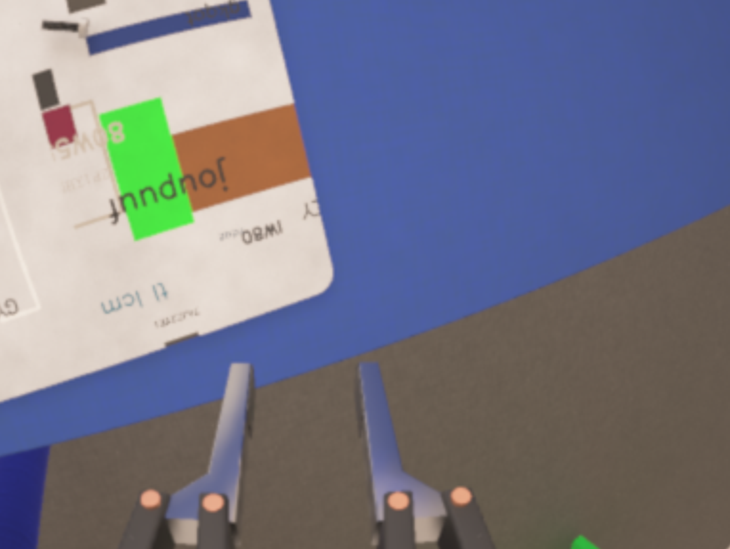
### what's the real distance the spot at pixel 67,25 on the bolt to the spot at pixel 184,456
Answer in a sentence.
The straight-line distance between the spot at pixel 67,25 on the bolt and the spot at pixel 184,456 is 121cm.

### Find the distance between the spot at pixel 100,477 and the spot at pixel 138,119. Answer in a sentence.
Measured in 3D, the distance from the spot at pixel 100,477 to the spot at pixel 138,119 is 120.2cm.

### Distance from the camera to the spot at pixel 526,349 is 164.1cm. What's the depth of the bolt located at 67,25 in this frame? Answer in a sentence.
Seen from the camera, the bolt located at 67,25 lies at a depth of 18.2cm.

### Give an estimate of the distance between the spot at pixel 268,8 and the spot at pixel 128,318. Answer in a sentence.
Measured in 3D, the distance from the spot at pixel 268,8 to the spot at pixel 128,318 is 16.4cm.

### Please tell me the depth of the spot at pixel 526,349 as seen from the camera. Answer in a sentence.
The distance from the camera to the spot at pixel 526,349 is 164.1cm.

